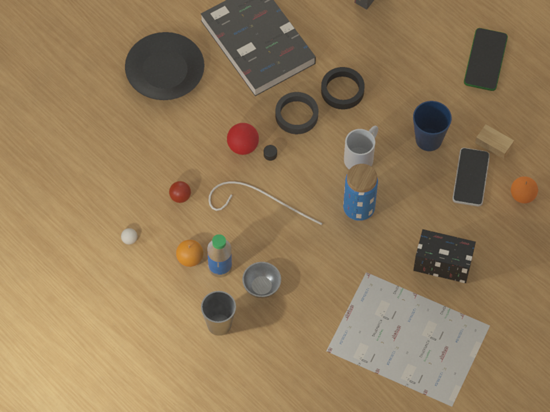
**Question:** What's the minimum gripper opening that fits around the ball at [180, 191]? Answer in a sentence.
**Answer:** The width across the ball at [180, 191] works out to 0.05 meters.

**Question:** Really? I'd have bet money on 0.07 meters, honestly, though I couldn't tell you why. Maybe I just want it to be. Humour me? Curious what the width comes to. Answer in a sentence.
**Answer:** Measured across, the ball at [180, 191] comes to 0.05 meters.

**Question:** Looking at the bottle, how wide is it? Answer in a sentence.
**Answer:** The bottle measures 0.05 meters across.

